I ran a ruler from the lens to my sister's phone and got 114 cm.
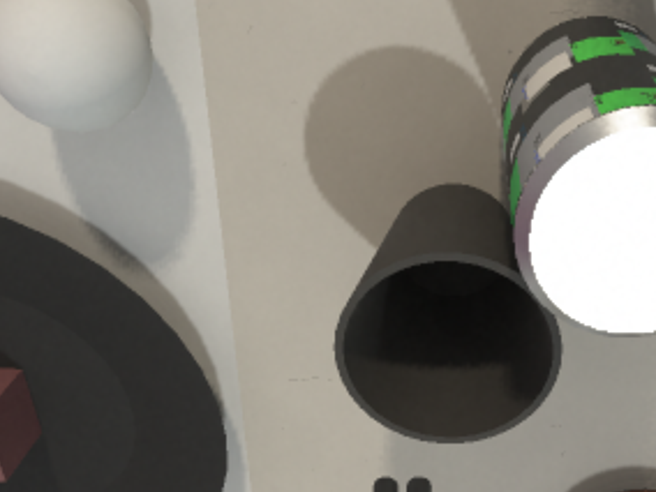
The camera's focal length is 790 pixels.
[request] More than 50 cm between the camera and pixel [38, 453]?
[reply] No.
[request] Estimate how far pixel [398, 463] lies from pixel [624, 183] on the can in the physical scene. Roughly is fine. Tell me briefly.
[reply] I get 24 cm.
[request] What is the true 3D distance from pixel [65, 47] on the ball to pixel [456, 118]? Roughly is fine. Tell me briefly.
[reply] 14 cm or so.
